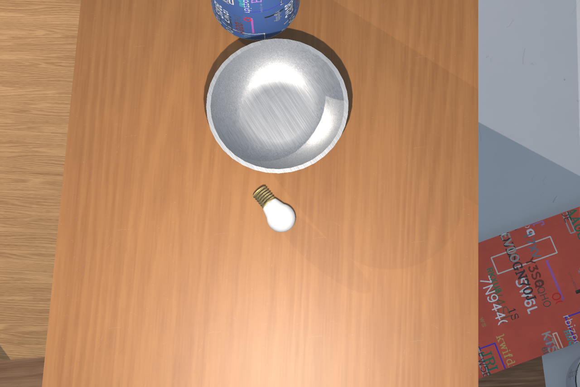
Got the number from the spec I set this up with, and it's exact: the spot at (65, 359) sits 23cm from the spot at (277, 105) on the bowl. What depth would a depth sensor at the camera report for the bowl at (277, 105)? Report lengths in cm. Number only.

76.1

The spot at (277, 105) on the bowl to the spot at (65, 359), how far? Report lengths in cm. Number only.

23

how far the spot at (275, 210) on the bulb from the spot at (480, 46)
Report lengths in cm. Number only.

55.3

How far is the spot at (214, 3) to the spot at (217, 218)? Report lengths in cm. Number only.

15.1

